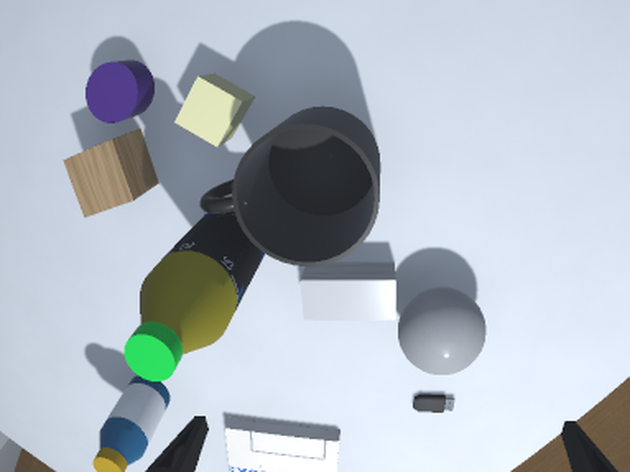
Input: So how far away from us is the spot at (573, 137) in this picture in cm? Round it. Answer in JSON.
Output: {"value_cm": 35}
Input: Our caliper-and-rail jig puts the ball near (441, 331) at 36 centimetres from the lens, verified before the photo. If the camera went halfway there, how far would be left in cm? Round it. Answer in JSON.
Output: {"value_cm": 18}
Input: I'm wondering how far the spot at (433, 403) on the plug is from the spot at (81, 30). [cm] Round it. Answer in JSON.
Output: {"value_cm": 47}
